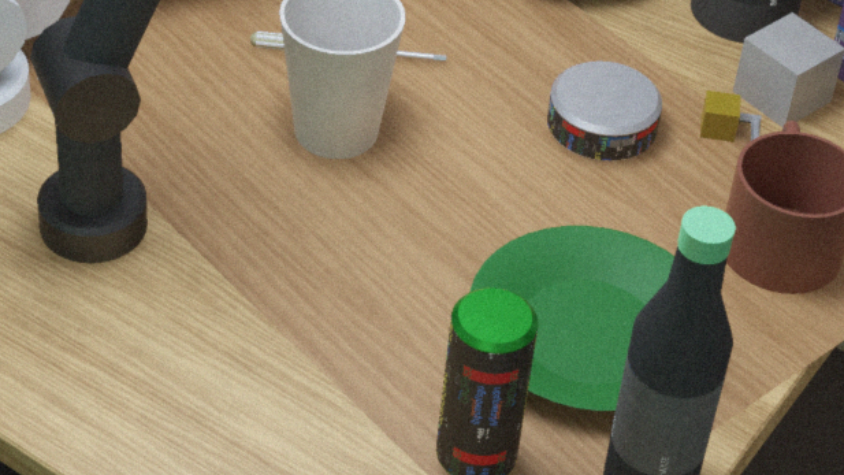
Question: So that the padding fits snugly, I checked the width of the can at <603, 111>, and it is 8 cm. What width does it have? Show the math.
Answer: Physical size = 8.0 cm (from the question)
So the width is 8.0 cm.
